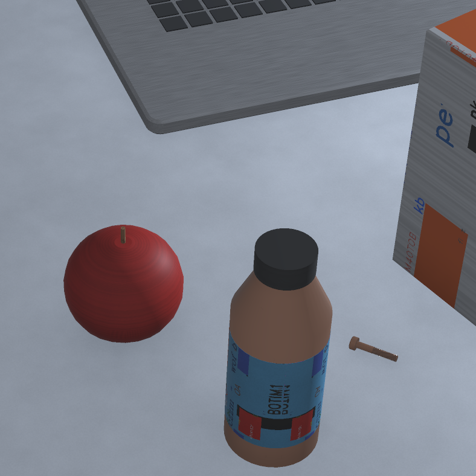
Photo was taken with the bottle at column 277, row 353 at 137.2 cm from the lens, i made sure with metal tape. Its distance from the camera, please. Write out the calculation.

Distance ≈ 137.2 cm (given)
There's nothing to calculate: the depth is 137.2 cm.
